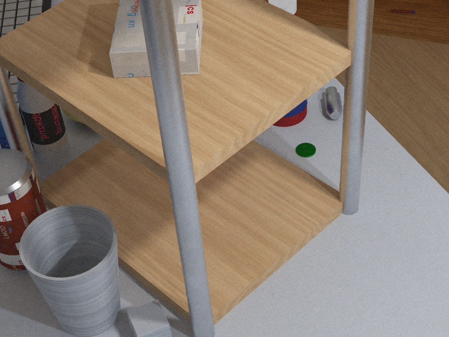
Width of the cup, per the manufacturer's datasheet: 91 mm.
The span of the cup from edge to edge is 91 mm.
